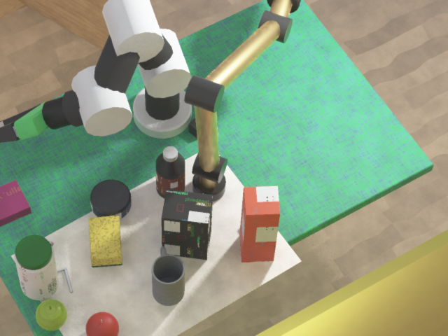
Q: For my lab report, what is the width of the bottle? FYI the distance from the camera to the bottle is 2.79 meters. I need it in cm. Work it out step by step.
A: Distance from the camera ~ 279.0 cm (your figure)
Edges: (156, 172), (185, 172)
Apparent size = 185 - 156 = 29 px
Focal length ~ 1340 px
Physical size = distance from the camera * apparent size / focal length = 279.0 * 29 / 1340 = 6.0 cm
